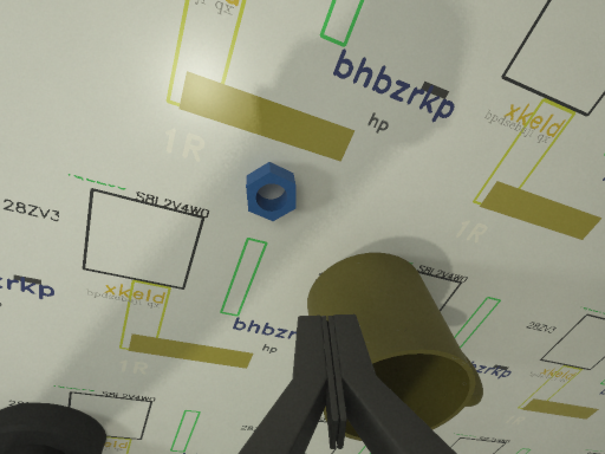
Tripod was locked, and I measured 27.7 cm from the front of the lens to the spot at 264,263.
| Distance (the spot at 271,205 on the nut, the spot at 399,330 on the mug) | 10.8 cm |
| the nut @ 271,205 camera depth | 24.2 cm |
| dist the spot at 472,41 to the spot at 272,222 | 15.8 cm |
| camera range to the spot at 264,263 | 27.7 cm |
